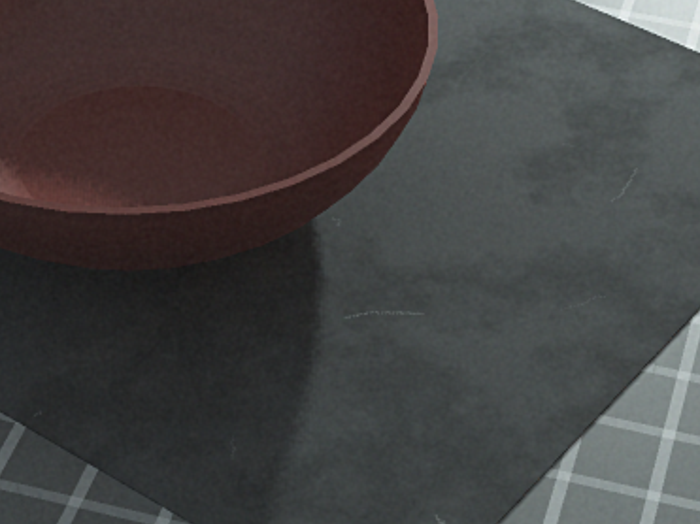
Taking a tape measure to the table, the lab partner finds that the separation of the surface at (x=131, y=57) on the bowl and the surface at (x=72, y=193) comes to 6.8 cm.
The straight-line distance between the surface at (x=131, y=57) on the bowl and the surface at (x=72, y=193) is 6.8 cm.
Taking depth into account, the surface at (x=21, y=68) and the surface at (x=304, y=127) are 9.4 cm apart.
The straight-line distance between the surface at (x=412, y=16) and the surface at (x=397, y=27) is 0.9 cm.
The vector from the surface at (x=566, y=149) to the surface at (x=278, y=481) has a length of 16.9 cm.
